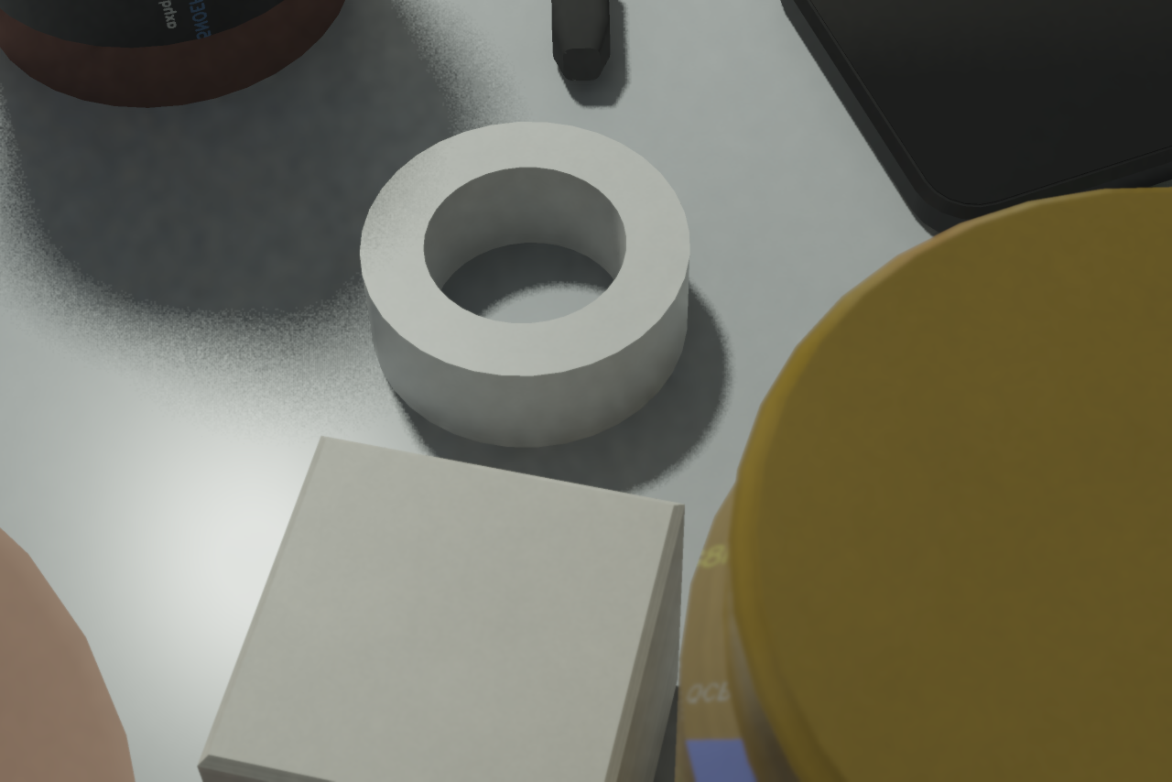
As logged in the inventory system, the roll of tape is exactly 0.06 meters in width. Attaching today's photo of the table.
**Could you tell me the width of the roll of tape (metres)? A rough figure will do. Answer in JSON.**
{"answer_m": 0.06}

